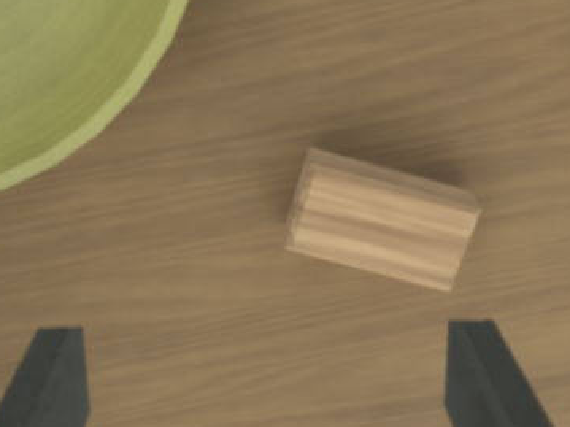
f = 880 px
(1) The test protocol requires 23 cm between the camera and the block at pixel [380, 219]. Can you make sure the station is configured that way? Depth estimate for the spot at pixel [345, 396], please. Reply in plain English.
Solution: In camera coordinates, the spot at pixel [345, 396] has a depth of 22.8 cm.
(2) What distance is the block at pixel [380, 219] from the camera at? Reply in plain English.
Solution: Relative to the camera, the block at pixel [380, 219] sits at a depth of 19.5 cm.
